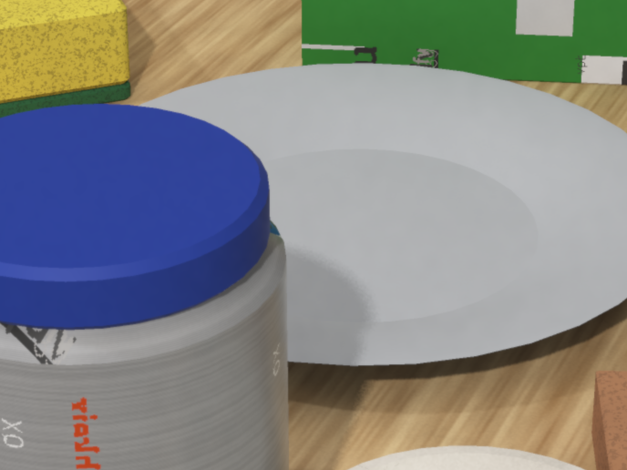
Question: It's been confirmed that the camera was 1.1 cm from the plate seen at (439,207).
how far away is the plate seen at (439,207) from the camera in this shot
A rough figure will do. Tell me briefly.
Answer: It looks closer to 69 cm, so I'd double-check that 1.1 cm.

